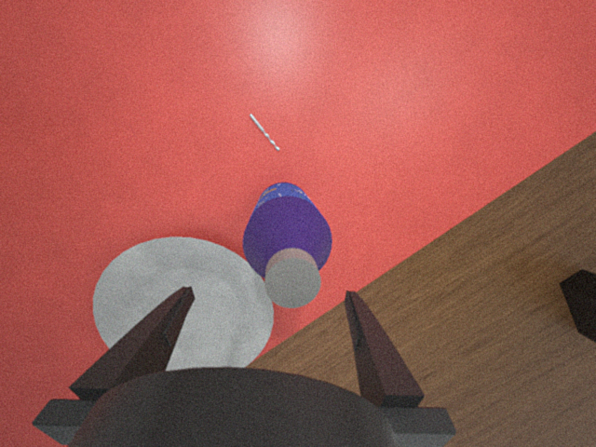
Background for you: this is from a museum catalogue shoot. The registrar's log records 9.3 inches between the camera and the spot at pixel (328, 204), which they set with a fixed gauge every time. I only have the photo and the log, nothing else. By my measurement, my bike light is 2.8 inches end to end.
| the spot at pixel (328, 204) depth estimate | 9.3 inches |
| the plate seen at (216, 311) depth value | 10.1 inches |
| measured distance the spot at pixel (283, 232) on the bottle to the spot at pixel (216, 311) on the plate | 7.7 inches |
